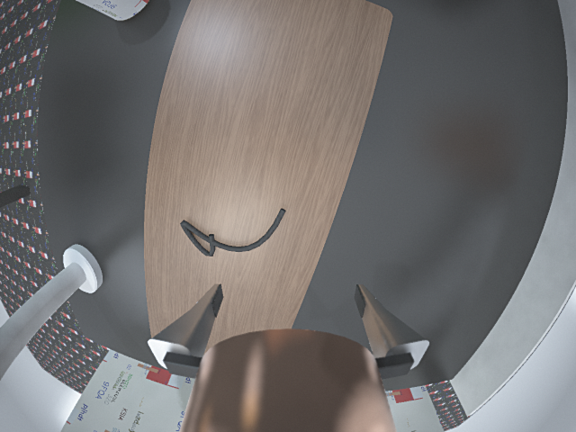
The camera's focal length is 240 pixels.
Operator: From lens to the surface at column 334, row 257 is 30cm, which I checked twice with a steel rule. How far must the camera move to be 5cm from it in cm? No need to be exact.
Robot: 25cm
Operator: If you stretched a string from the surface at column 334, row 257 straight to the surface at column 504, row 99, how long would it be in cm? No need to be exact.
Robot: 35cm
